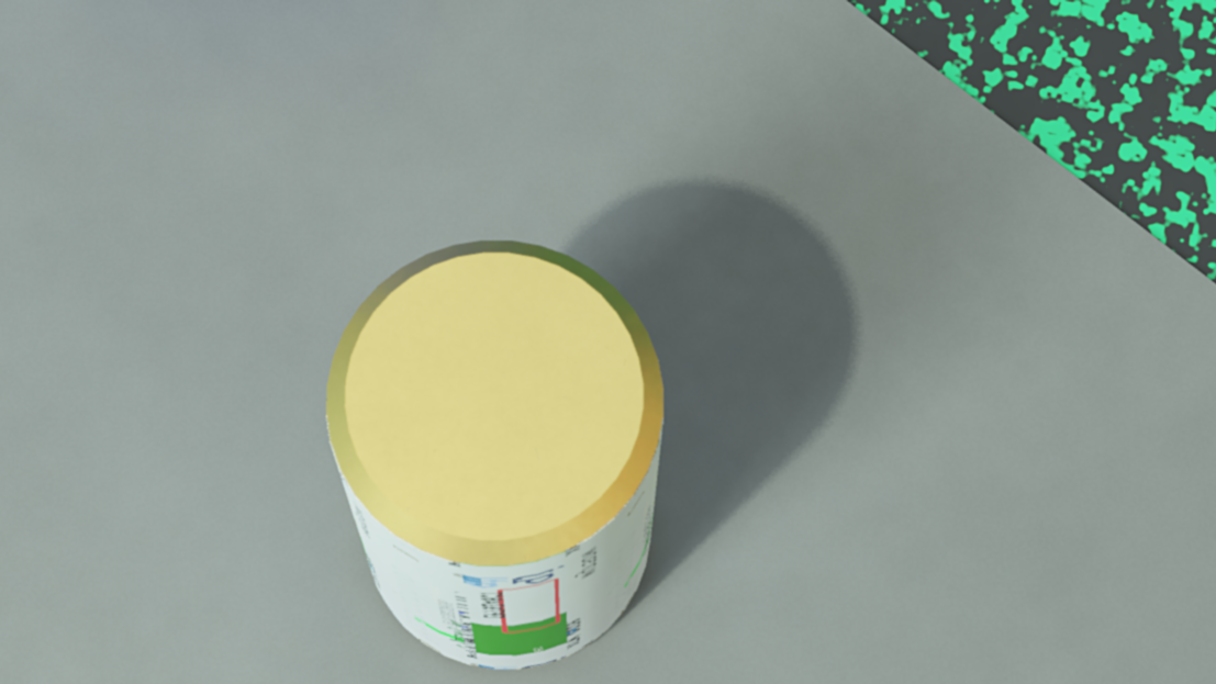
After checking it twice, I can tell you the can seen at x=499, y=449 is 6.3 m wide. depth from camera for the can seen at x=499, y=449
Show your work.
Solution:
6.3 m can't be right, so I'll go by the picture.
Real size ≈ 6.3 cm
Edges: (334, 455), (658, 455)
Size in pixels = 658 - 334 = 324 px
Focal length ≈ 3000 px
Depth = focal length × real size / size in pixels = 3000 × 6.3 / 324 = 58.3 cm
